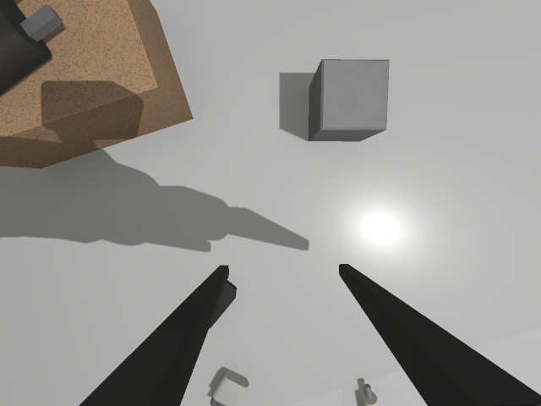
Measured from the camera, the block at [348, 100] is 0.136 meters away.
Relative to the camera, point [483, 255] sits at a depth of 0.19 meters.
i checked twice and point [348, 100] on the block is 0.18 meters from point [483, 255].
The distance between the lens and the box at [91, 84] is 0.115 meters.
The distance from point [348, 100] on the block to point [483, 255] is 0.18 meters.
